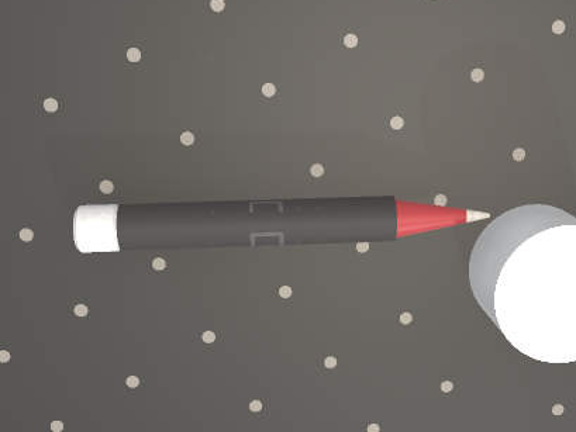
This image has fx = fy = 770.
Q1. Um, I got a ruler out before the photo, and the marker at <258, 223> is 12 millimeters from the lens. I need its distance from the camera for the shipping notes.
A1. It looks closer to 218 millimeters, so I'd double-check that 12 millimeters.

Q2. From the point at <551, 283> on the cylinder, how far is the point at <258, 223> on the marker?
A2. About 84 millimeters.

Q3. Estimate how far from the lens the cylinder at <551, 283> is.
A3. About 210 millimeters.

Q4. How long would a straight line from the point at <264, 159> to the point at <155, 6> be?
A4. About 52 millimeters.

